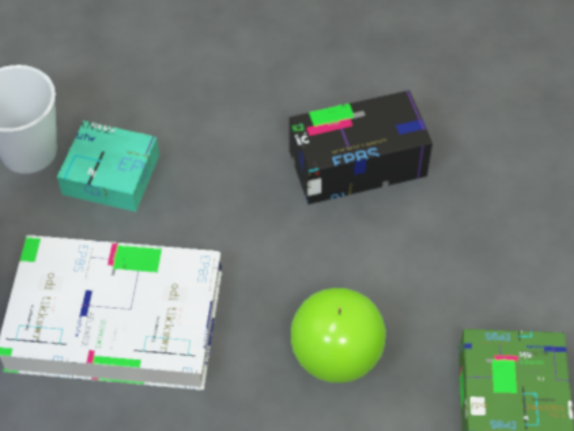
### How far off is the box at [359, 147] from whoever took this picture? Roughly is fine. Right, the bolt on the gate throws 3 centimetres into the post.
111 centimetres.

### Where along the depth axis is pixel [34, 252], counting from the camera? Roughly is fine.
108 centimetres.

